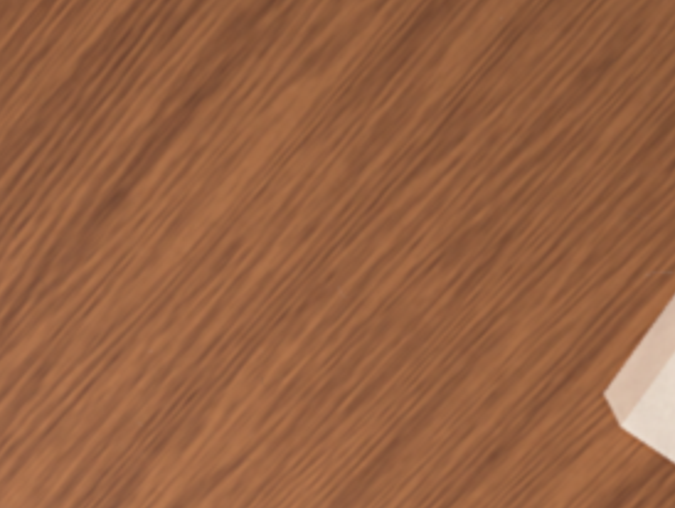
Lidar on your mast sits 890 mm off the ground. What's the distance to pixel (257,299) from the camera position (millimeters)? 269 mm
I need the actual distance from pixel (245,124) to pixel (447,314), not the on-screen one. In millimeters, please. 82 mm
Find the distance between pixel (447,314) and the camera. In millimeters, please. 258 mm
